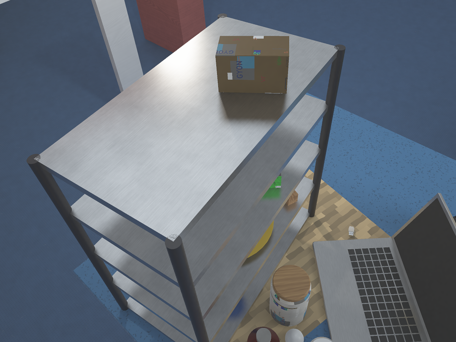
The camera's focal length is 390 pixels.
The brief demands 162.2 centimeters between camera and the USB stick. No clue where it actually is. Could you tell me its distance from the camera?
109.5 centimeters
